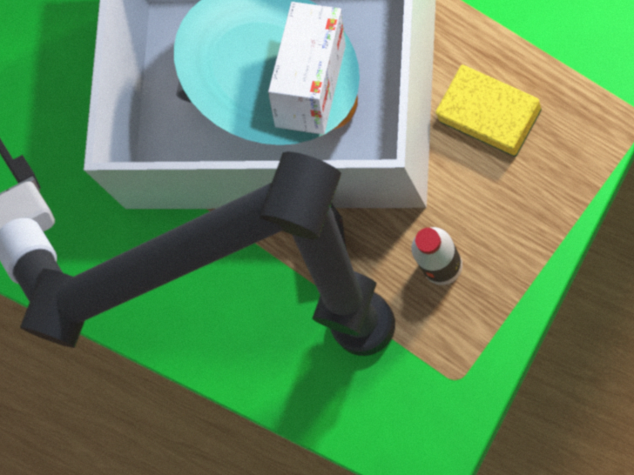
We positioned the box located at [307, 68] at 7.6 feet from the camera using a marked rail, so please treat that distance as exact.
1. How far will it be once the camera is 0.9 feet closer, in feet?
6.7 feet
